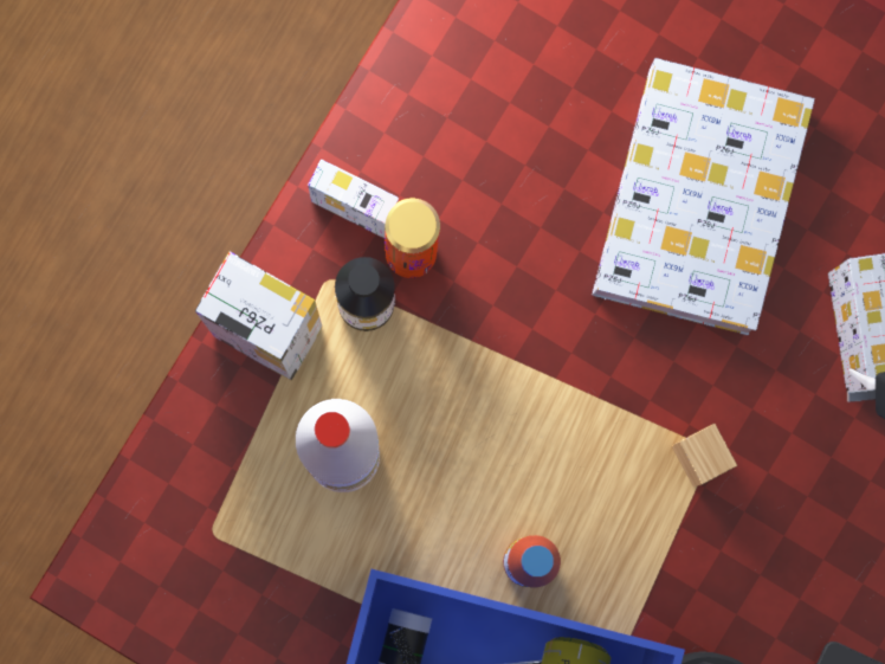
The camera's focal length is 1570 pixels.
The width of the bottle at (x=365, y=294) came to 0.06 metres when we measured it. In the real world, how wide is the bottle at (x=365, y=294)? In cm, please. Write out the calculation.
Physical size ≈ 6.0 cm, as given
So the width is 6.0 cm.
